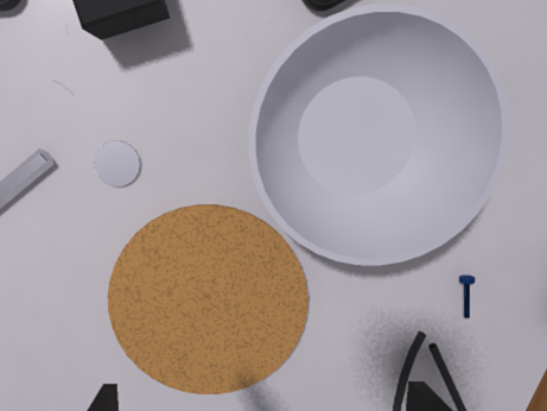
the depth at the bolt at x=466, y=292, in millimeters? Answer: 254 millimetres
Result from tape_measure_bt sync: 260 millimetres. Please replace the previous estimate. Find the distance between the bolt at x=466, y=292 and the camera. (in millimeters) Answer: 260 millimetres
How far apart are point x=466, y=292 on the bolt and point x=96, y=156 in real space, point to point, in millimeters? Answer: 202 millimetres
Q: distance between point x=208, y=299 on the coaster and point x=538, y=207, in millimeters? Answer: 175 millimetres
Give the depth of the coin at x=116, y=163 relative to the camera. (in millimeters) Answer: 229 millimetres
